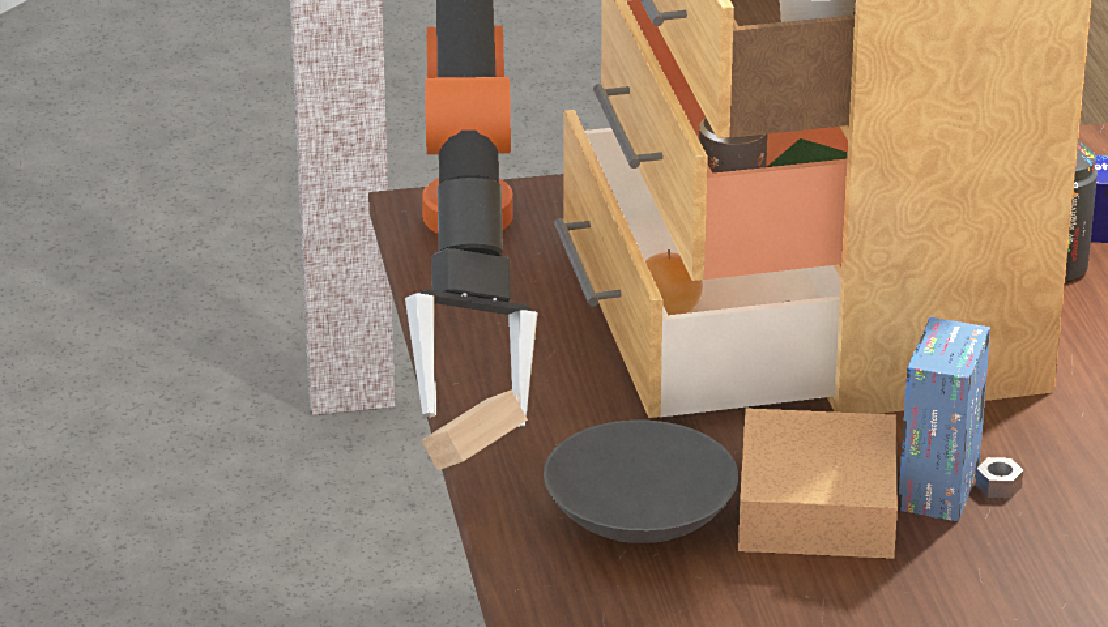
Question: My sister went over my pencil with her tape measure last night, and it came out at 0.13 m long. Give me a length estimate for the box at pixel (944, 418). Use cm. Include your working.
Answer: Depth ≈ 309.2 cm
Edge pixels: (935, 516), (951, 321)
Span in the image = √((951 - 935)² + (516 - 321)²) = 196 px
Focal length ≈ 3270 px
Physical span = depth · span in the image / focal length = 309.2 · 196 / 3270 = 18.5 cm
